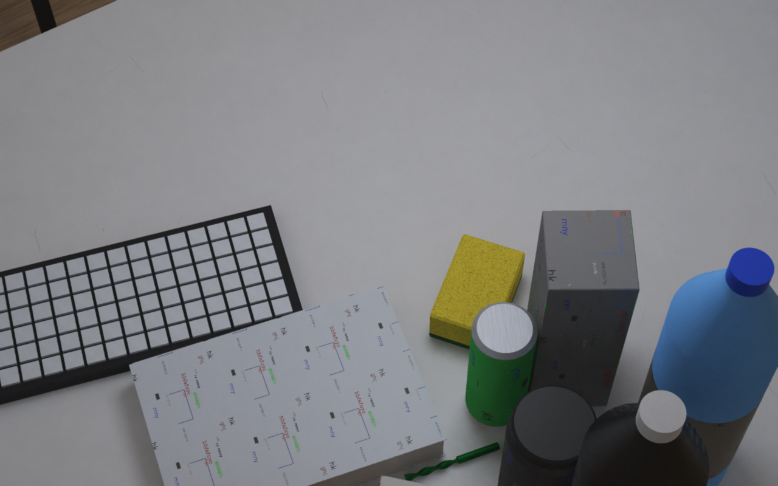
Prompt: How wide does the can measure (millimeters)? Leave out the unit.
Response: 51

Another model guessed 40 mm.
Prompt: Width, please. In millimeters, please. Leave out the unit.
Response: 51

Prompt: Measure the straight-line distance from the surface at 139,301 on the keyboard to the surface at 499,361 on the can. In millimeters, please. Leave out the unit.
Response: 356

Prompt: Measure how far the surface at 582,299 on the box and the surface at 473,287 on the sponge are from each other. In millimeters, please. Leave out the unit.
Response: 193

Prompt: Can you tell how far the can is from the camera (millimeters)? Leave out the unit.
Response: 1137

